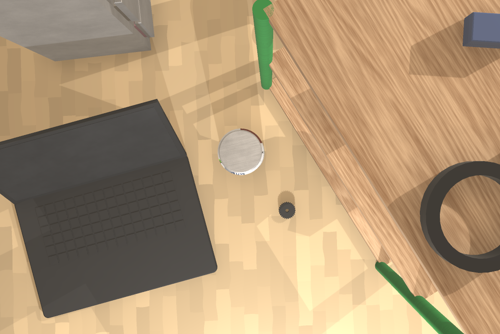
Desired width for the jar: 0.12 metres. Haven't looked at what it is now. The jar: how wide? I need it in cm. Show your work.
Depth ≈ 111.8 cm
Endpoints: (217, 151), (264, 151)
Span in the image = 264 − 217 = 47 px
Focal length ≈ 660 px
True span = depth × span in the image / focal length = 111.8 × 47 / 660 = 8.0 cm
